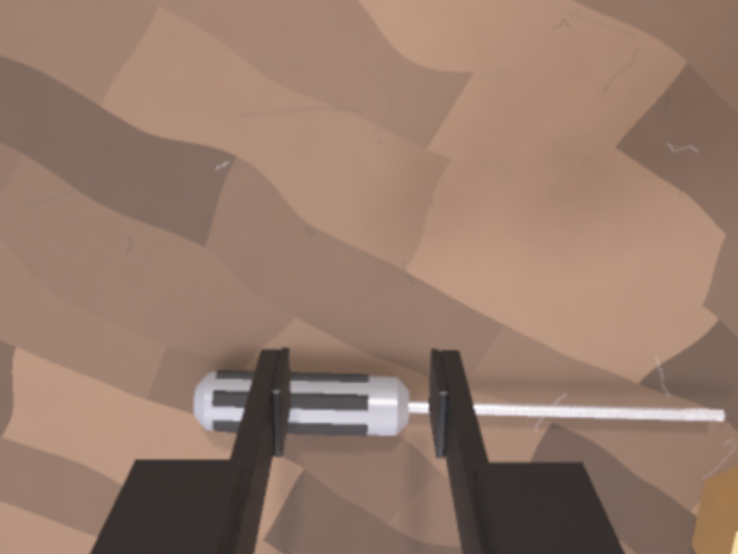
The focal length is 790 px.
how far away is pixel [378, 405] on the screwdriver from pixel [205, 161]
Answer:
7 cm
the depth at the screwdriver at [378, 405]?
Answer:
18.9 cm
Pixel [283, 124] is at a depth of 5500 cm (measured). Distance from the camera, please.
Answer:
Roughly 17.6 cm. The 5500 cm figure must have the wrong number or unit.
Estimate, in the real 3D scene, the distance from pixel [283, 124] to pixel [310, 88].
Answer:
1 cm
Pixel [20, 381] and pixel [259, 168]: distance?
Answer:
8.6 cm
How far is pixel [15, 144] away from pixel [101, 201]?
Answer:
2.2 cm
